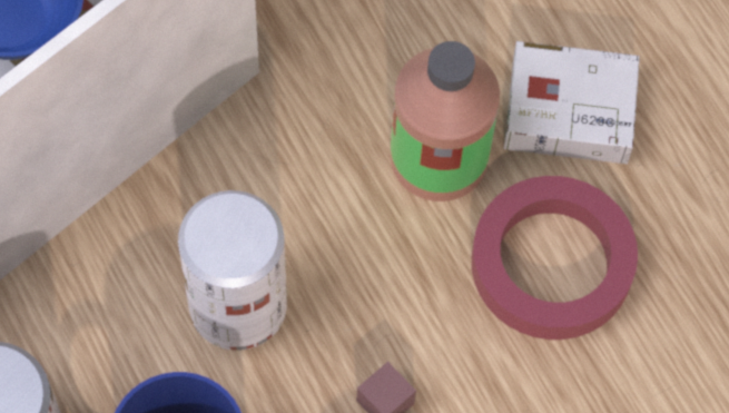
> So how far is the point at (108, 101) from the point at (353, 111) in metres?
~0.21 metres
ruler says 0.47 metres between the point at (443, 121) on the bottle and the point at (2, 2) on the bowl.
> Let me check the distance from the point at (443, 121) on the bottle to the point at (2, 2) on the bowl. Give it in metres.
I get 0.47 metres.
